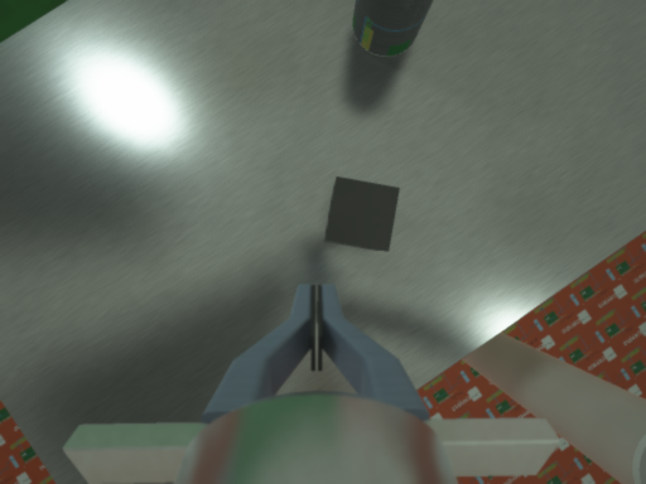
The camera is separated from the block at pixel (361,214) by 8.8 inches.
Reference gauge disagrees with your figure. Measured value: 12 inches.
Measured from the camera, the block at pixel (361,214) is 12 inches away.
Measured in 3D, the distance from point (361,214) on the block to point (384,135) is 5.6 inches.
